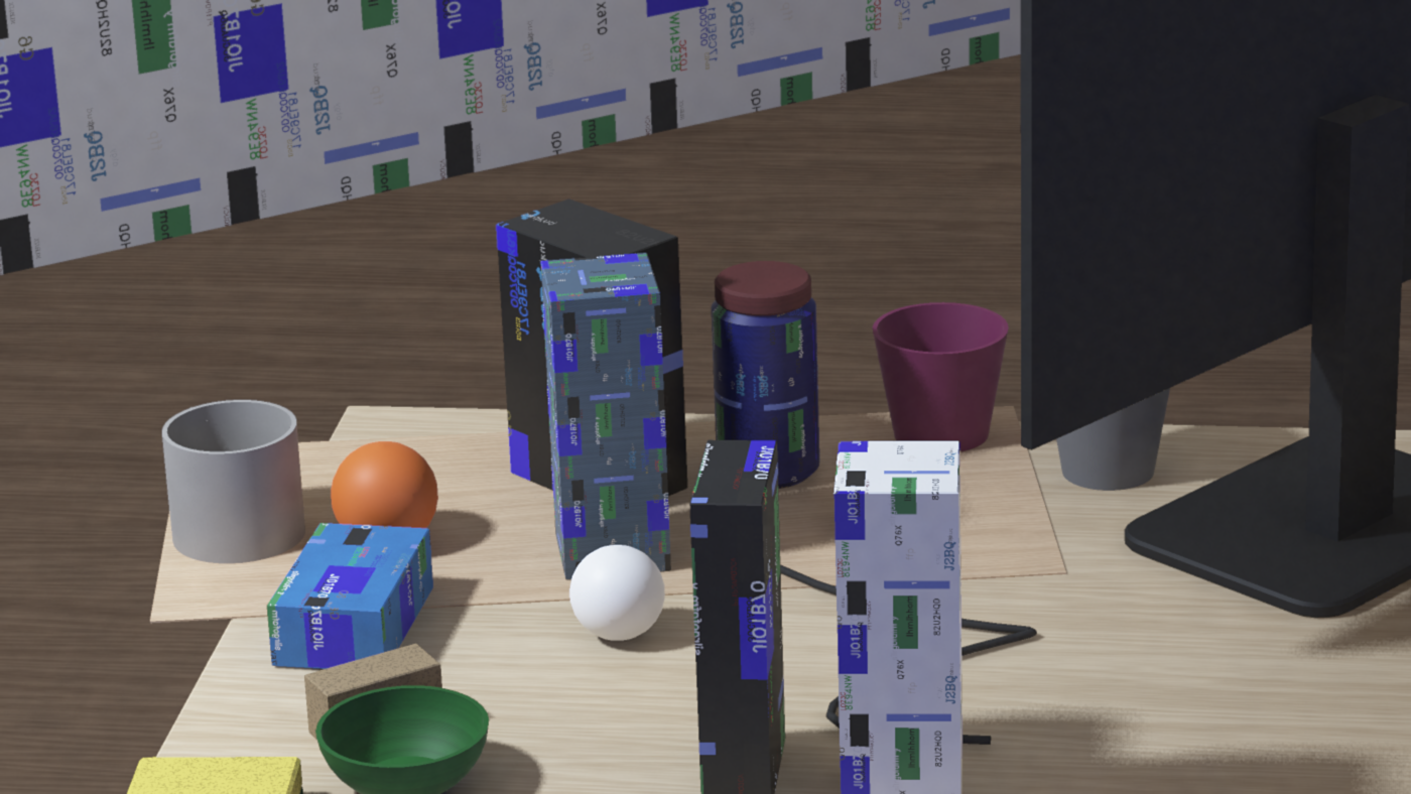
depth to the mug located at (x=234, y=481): 2.42 m
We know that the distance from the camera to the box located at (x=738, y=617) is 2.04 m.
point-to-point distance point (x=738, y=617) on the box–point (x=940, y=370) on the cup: 0.47 m
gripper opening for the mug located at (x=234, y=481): 0.08 m
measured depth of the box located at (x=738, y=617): 2.04 m
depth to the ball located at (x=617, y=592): 2.24 m
